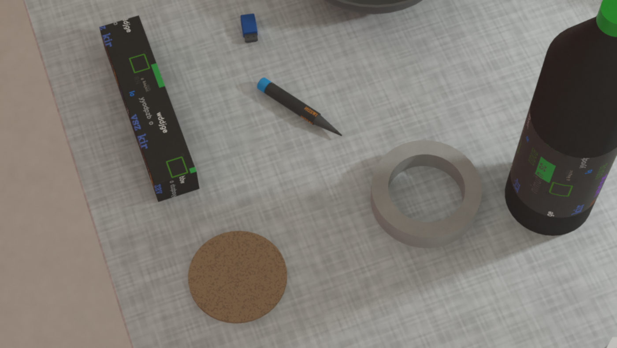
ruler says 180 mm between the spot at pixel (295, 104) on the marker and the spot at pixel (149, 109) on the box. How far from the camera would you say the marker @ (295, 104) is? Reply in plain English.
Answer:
1477 mm.
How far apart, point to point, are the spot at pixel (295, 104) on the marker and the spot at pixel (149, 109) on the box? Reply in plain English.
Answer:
It comes to 180 mm.
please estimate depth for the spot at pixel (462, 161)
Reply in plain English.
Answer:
1423 mm.
